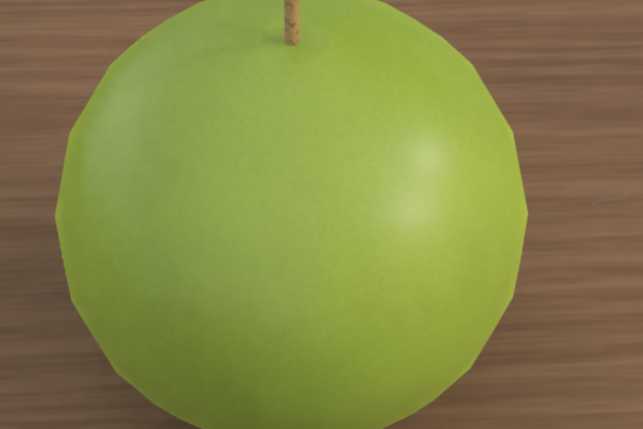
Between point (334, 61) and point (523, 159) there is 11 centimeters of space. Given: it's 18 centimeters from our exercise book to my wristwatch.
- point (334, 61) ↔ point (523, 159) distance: 11 centimeters
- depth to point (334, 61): 21.3 centimeters
